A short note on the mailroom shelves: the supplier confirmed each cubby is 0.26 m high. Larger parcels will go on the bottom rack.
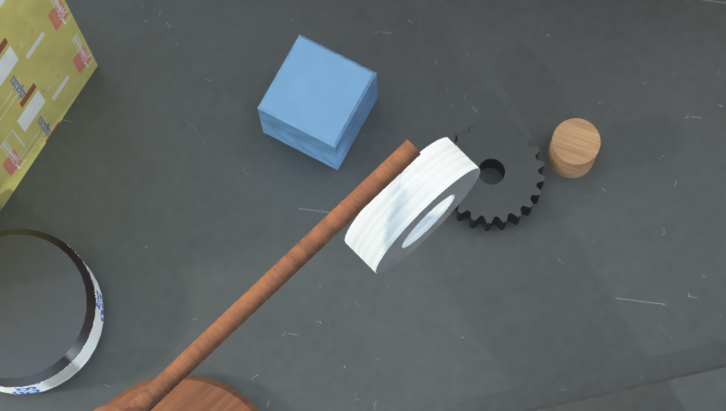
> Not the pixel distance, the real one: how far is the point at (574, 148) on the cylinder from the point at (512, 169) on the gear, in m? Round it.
0.04 m
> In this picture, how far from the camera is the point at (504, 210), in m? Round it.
0.91 m
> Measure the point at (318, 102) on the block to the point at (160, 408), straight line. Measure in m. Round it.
0.18 m
